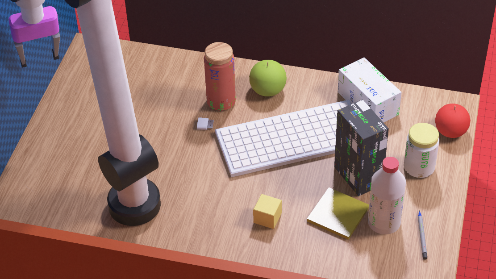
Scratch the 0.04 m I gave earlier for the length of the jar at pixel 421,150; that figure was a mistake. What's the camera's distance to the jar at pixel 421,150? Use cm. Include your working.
Real size ≈ 11.5 cm
Endpoints: (418, 177), (425, 123)
Size in pixels = √((425 − 418)² + (177 − 123)²) = 54 px
Focal length ≈ 1090 px
Distance from the camera = focal length × real size / size in pixels = 1090 × 11.5 / 54 = 232.1 cm
